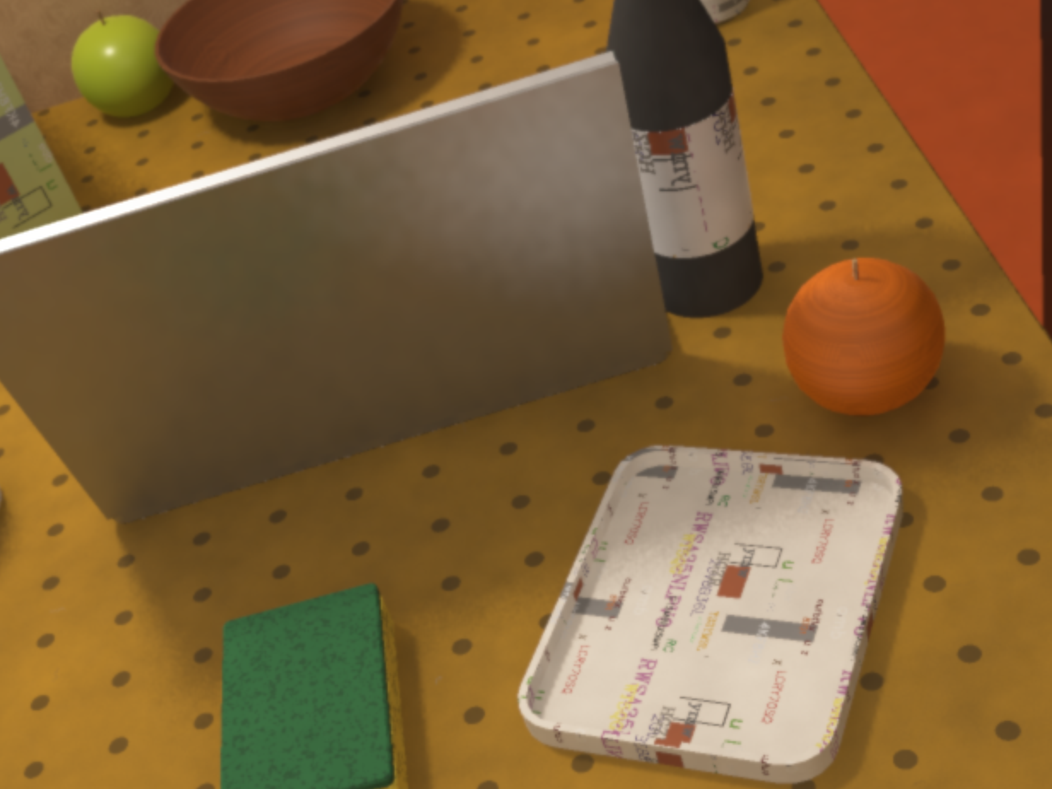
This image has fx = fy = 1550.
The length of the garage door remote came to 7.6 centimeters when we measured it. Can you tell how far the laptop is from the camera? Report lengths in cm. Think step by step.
Physical size ≈ 30.8 cm
Edge pixels: (15, 399), (644, 204)
Size in the image = √((644 − 15)² + (399 − 204)²) = 659 px
Depth = focal length × physical size / size in the image = 1550 × 30.8 / 659 = 72.4 cm
